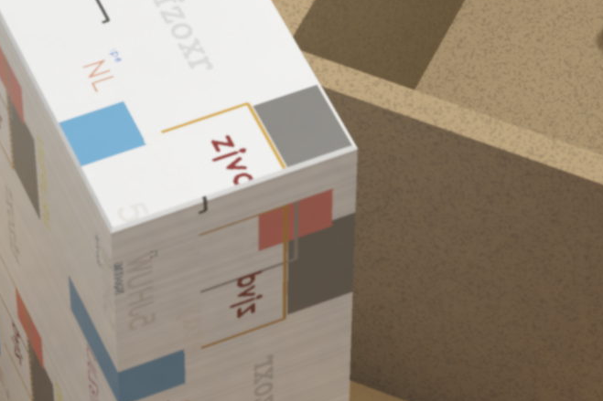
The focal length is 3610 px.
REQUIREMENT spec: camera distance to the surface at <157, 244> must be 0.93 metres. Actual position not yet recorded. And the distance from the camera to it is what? 0.77 metres
